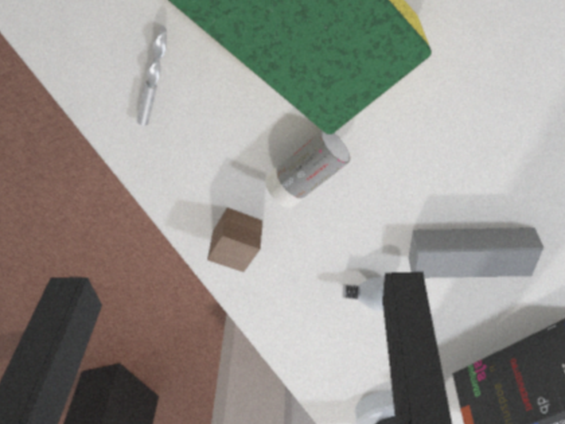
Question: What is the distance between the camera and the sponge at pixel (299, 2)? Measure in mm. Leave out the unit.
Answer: 217

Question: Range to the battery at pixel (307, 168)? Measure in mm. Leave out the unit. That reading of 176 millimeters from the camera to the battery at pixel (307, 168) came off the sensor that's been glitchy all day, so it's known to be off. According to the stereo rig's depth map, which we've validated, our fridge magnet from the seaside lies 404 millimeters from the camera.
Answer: 302

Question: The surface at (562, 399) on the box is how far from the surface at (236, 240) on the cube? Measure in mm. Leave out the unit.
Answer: 299

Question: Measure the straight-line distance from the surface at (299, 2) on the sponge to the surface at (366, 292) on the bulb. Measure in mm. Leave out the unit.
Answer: 239

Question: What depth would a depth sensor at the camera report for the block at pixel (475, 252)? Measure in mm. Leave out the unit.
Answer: 352

